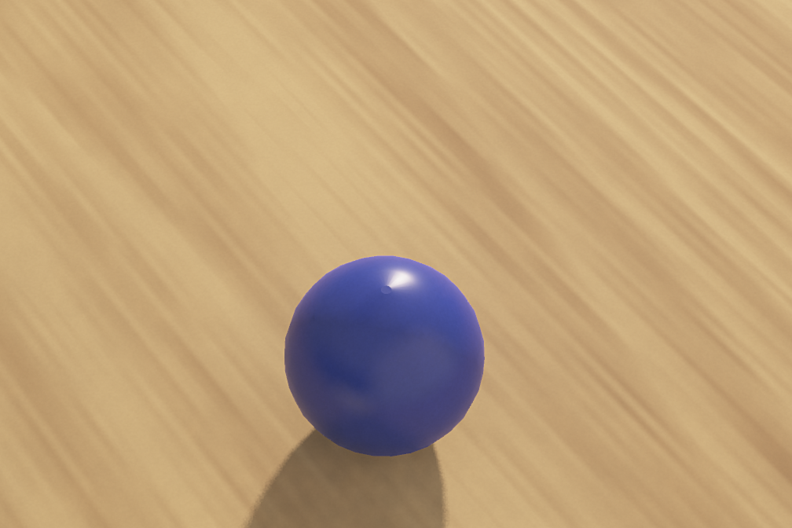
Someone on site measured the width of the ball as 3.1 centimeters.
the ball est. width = 3.1 centimeters
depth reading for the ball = 26.6 centimeters
